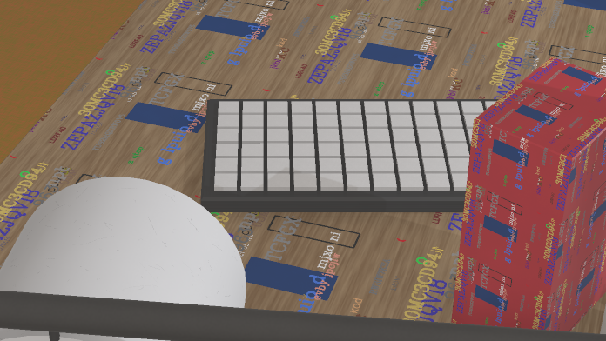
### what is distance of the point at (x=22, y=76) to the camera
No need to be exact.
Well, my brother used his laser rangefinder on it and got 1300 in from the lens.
About 89 in, going by the photo. Is 1300 in a typo?

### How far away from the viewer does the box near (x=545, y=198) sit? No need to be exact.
approx. 28 in

